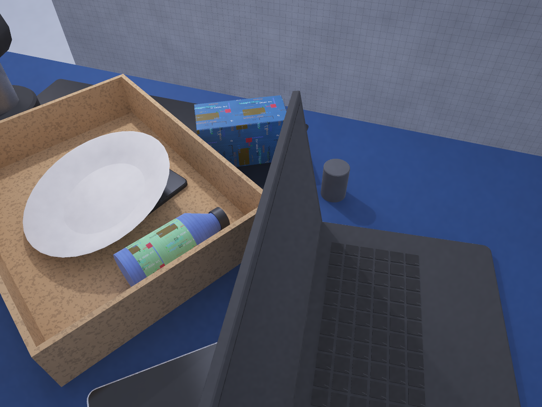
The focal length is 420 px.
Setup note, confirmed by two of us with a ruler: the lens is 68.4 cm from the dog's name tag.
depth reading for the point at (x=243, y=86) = 113.5 cm
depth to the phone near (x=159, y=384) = 43.7 cm
